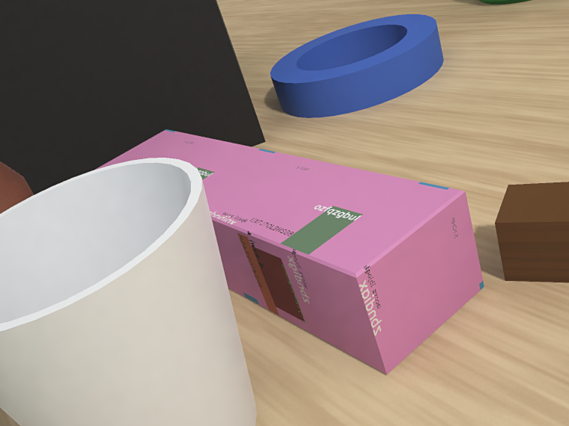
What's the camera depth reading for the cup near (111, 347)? about 139 millimeters
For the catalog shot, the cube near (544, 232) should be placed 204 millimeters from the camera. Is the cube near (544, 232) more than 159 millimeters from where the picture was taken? yes
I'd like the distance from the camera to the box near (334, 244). about 194 millimeters
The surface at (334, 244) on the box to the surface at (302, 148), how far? about 183 millimeters
